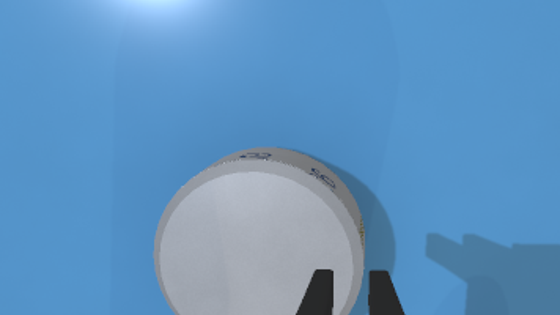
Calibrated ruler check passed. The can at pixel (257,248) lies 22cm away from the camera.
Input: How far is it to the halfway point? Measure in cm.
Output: 11 centimeters.
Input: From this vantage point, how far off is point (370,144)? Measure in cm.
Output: ~23.9 centimeters.
